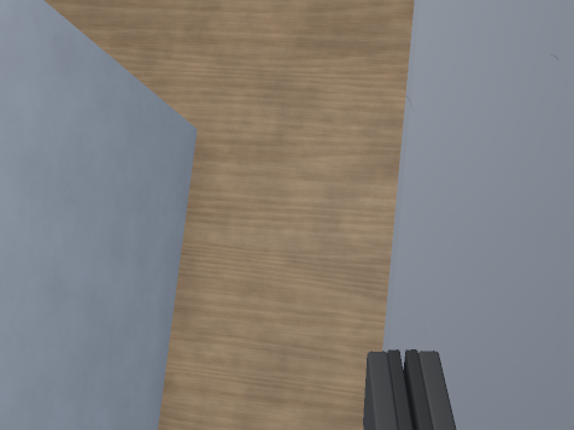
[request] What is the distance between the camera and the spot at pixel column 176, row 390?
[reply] Approximately 980 millimetres
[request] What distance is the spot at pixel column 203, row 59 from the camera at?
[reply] Approximately 1053 millimetres
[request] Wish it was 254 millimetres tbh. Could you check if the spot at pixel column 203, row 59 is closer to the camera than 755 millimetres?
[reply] No
